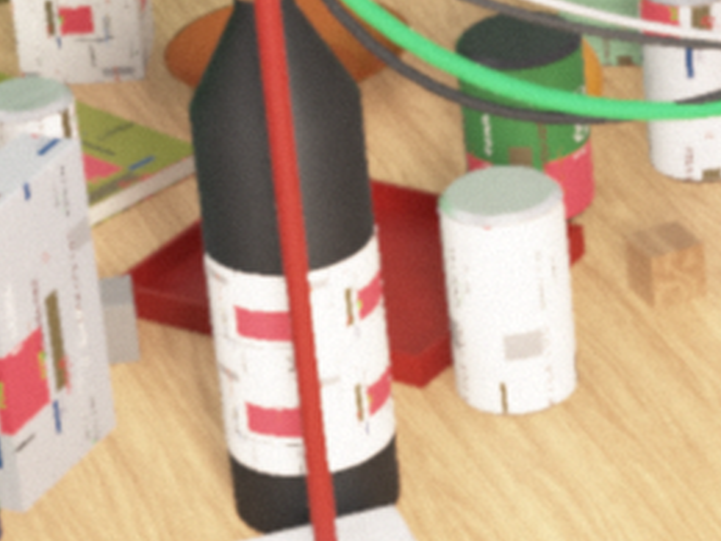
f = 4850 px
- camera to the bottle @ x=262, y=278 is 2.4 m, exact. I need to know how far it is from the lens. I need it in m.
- 2.4 m
